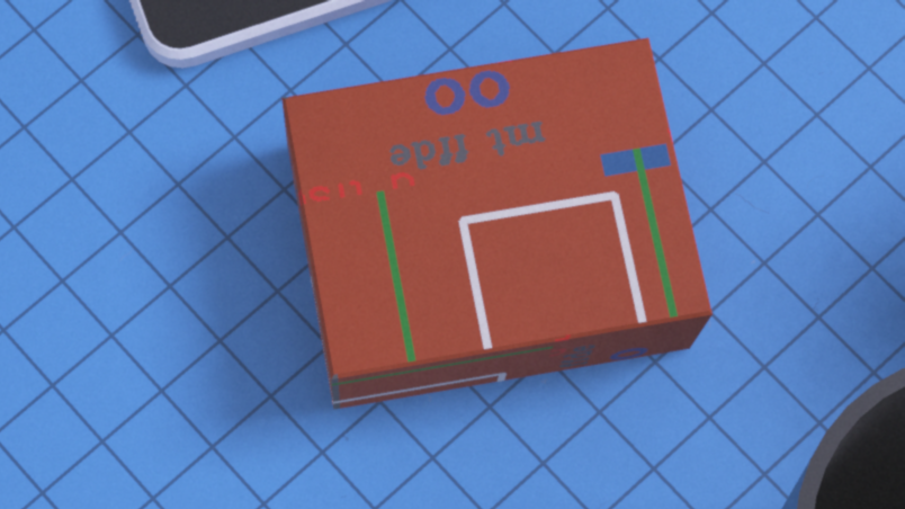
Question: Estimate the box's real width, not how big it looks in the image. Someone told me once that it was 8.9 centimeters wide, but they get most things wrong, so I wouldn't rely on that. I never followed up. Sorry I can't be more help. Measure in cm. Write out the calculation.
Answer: Distance from the camera ≈ 39.9 cm
Edge pixels: (306, 253), (684, 189)
Size in pixels = √((684 - 306)² + (253 - 189)²) = 383 px
Focal length ≈ 1780 px
Actual size = distance from the camera × size in pixels / focal length = 39.9 × 383 / 1780 = 8.6 cm
